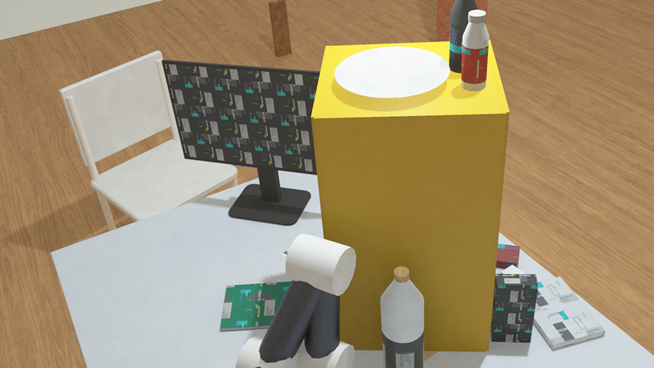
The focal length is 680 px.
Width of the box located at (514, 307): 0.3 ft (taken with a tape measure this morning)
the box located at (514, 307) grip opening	0.3 ft
